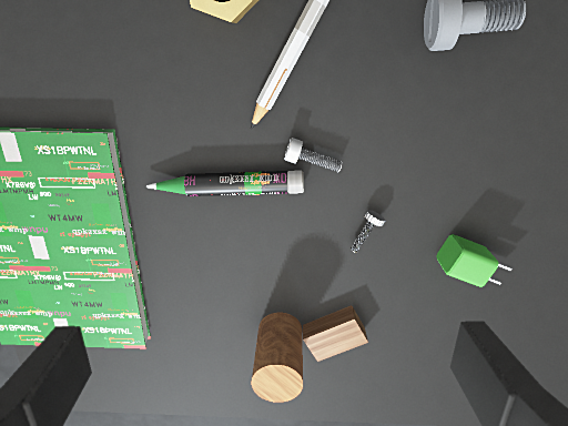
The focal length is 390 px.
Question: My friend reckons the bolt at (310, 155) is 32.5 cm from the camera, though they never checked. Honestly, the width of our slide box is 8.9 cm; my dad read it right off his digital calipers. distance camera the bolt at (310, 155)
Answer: 25.1 cm

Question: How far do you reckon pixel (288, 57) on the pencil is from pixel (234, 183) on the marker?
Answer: 8.5 cm

